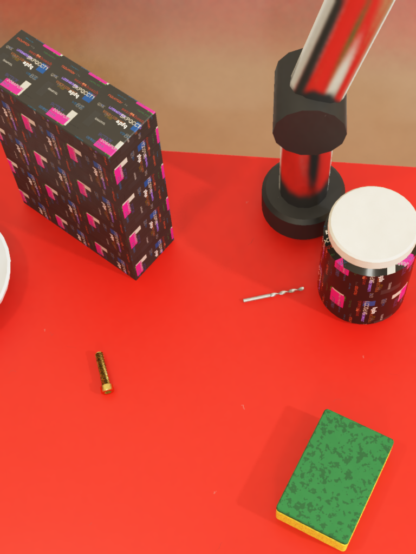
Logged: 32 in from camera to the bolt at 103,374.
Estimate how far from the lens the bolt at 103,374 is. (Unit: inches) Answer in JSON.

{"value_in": 32}

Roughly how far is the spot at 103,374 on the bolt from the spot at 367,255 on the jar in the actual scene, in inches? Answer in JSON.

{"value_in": 9.6}

